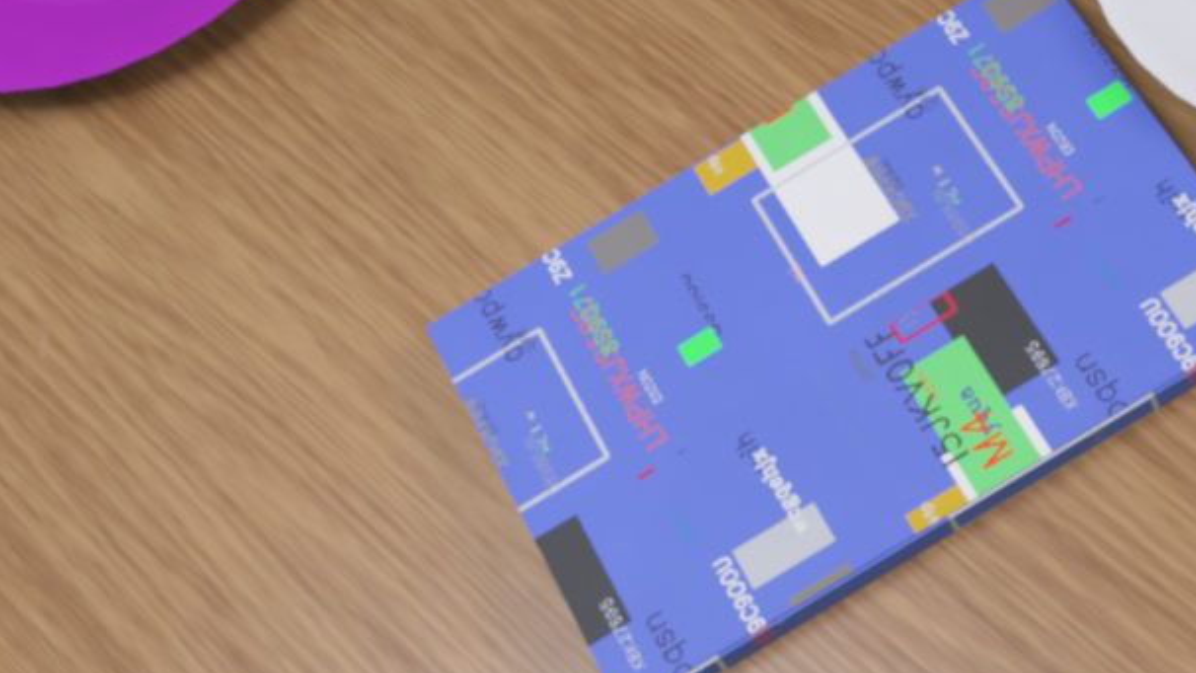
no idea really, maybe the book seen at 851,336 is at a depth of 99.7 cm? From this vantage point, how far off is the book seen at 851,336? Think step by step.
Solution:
True size ≈ 23.6 cm
Opposite edges: (529, 527), (1169, 140)
Apparent size = √((1169 - 529)² + (527 - 140)²) = 748 px
Focal length ≈ 3050 px
Distance from the camera = focal length · true size / apparent size = 3050 · 23.6 / 748 = 96.2 cm
